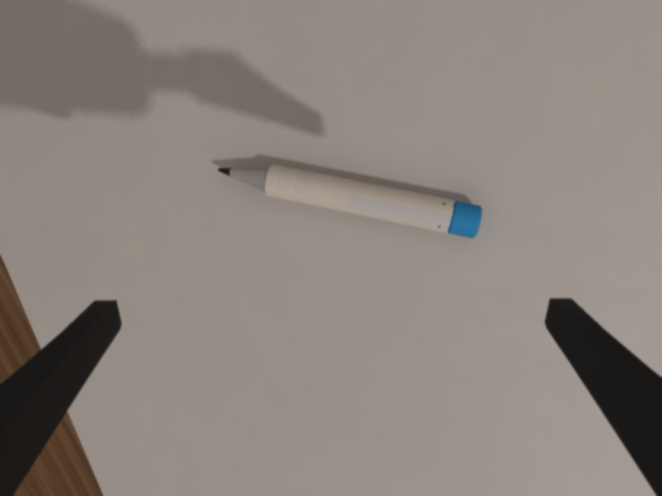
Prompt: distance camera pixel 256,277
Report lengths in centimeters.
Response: 25

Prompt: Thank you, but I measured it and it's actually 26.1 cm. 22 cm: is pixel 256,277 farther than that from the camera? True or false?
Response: true

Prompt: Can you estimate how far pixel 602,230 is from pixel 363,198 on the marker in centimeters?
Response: 11.6

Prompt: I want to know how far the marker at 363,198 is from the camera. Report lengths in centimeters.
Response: 23

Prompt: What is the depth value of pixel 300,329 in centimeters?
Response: 26

